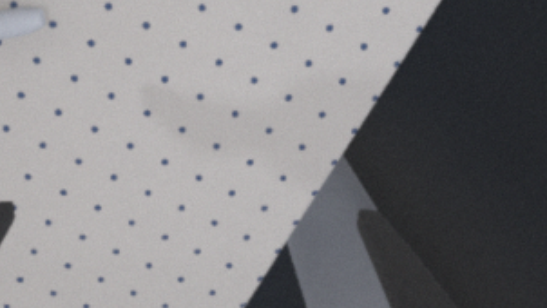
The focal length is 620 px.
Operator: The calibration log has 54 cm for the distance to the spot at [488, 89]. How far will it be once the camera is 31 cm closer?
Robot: 23 cm
